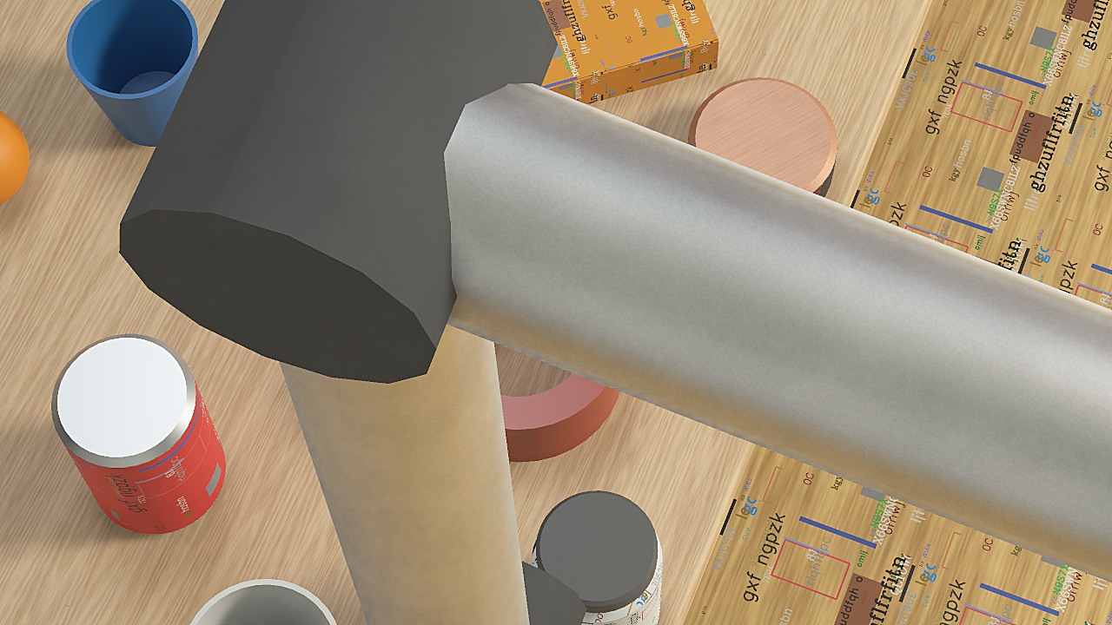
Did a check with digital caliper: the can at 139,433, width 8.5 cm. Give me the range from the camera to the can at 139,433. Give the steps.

Physical size = 8.5 cm (from the question)
Endpoints: (77, 466), (203, 403)
Size in the image = √((203 - 77)² + (466 - 403)²) = 141 px
Focal length ≈ 2350 px
Distance = focal length · physical size / size in the image = 2350 · 8.5 / 141 = 141.7 cm
